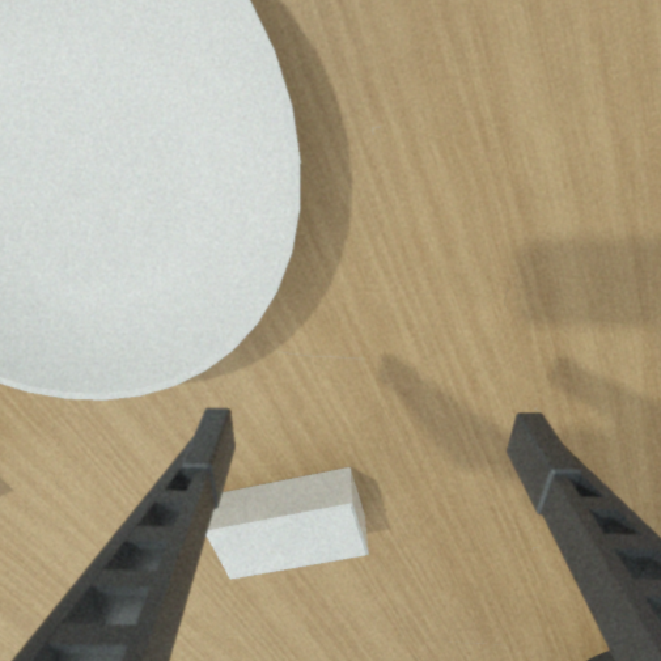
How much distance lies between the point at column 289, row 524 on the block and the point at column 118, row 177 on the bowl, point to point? It's about 16.9 cm.
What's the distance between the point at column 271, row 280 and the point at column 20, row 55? Roughly 11.3 cm.
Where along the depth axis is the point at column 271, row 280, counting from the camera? About 15 cm.
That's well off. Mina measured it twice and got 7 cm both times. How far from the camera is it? The stated value is 7 cm.
